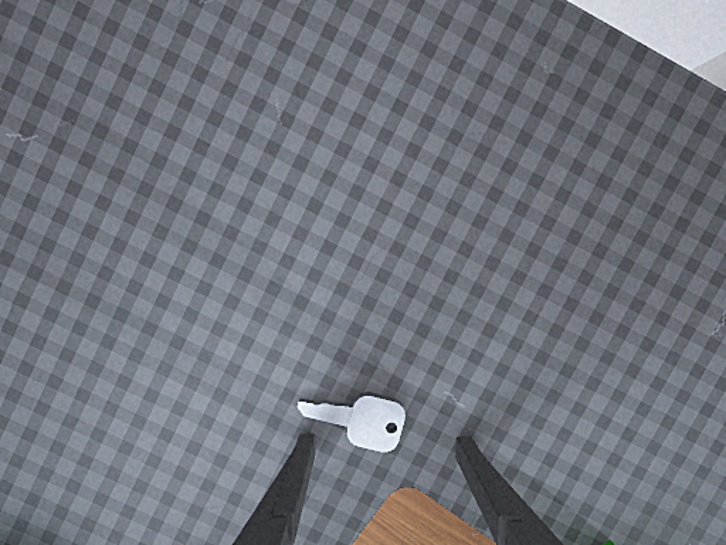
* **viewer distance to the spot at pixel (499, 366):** 11.6 centimetres
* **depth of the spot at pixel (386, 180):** 11.2 centimetres
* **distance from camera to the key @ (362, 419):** 11.3 centimetres
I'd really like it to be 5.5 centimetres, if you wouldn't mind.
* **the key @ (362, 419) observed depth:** 11.3 centimetres
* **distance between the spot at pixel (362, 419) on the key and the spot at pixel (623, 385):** 9.5 centimetres
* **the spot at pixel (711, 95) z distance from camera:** 11.2 centimetres
